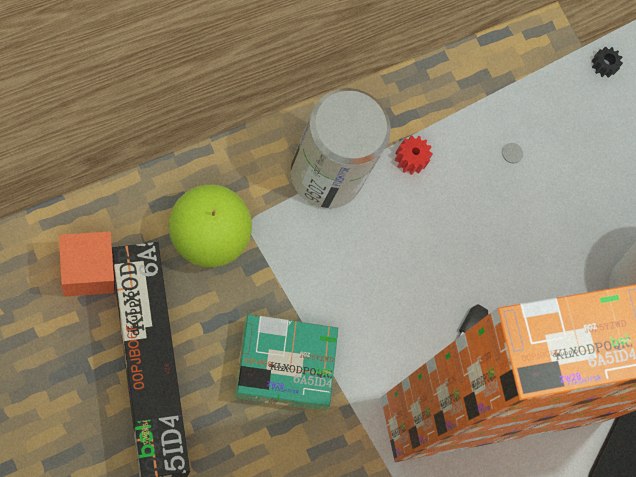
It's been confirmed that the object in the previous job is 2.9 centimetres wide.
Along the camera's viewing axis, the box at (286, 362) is 100.6 centimetres out.
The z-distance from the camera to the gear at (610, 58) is 116.1 centimetres.
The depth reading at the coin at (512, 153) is 112.1 centimetres.
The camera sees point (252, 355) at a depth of 100.3 centimetres.
